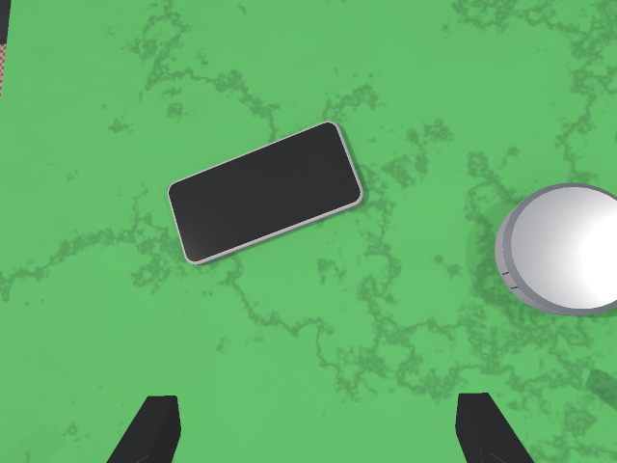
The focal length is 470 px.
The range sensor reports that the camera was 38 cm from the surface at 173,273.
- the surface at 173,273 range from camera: 38 cm
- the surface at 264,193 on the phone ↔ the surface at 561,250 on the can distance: 21.1 cm
